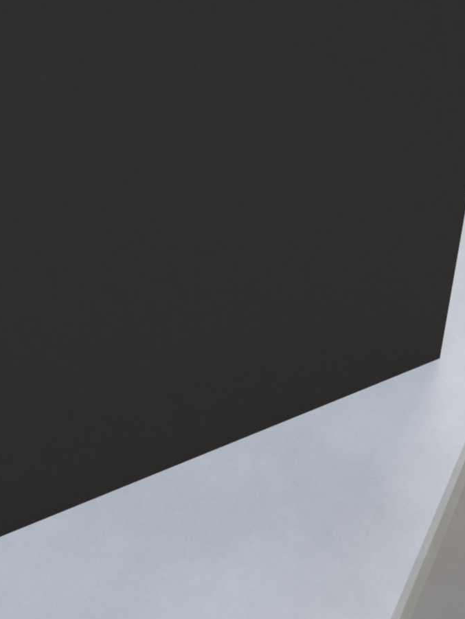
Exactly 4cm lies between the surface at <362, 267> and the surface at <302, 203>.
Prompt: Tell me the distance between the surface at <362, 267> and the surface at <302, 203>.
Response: Measured in 3D, the distance from the surface at <362, 267> to the surface at <302, 203> is 4cm.

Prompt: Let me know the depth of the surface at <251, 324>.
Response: The surface at <251, 324> sits 34cm from the camera.

